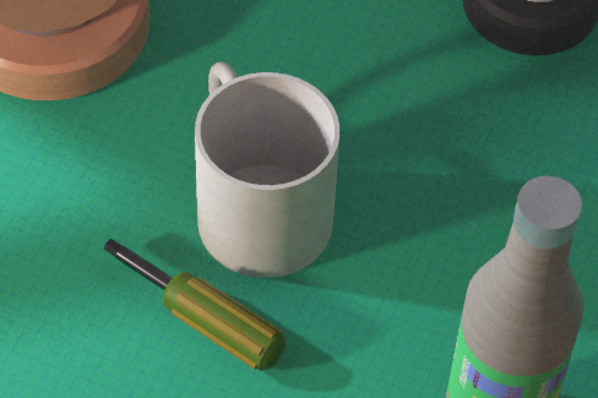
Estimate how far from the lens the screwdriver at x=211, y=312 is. around 109.4 cm
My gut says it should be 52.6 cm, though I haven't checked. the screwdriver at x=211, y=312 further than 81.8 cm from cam yes
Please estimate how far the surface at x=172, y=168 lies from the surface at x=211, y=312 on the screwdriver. around 12.5 cm
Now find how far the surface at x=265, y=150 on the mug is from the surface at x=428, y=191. around 10.5 cm
